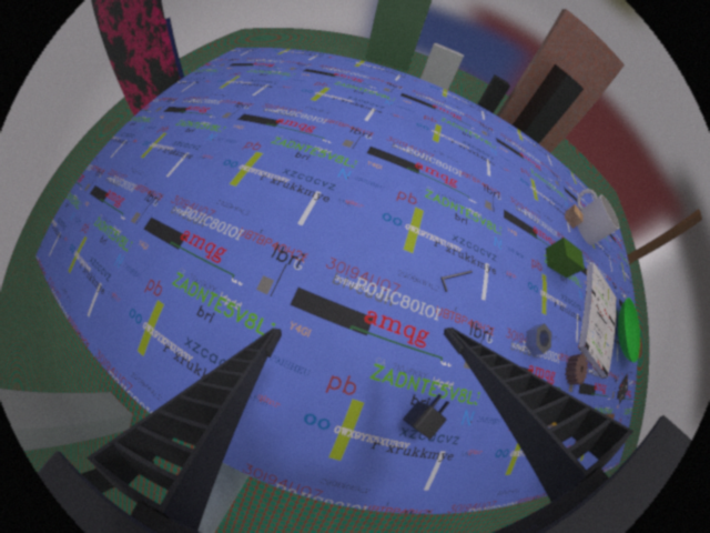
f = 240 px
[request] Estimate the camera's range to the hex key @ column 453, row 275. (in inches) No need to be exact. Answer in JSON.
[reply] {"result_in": 11}
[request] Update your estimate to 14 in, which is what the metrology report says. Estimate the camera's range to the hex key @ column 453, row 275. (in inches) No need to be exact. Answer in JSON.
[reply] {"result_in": 14}
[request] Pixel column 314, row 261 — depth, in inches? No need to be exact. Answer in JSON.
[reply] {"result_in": 13}
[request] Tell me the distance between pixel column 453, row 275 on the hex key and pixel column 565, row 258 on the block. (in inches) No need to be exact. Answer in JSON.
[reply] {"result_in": 12}
